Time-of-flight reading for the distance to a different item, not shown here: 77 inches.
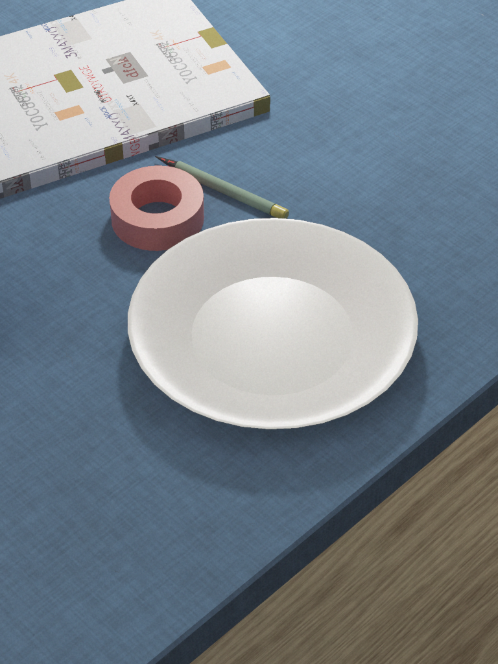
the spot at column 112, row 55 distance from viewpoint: 41.1 inches
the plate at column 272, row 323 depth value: 34.6 inches
